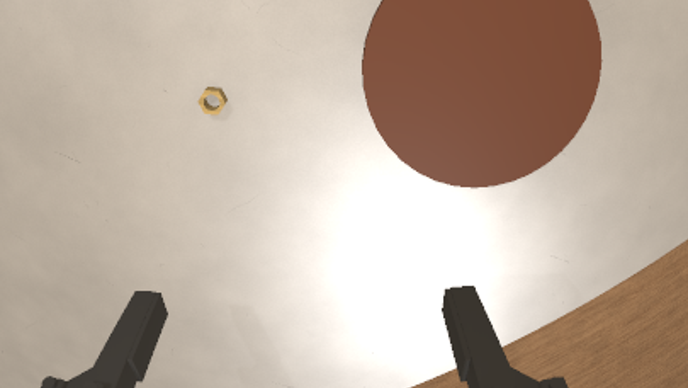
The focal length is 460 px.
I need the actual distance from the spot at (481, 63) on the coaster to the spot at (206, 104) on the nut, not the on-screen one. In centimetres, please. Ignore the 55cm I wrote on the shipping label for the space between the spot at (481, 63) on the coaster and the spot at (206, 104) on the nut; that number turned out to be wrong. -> around 11cm
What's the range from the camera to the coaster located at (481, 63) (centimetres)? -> around 17cm
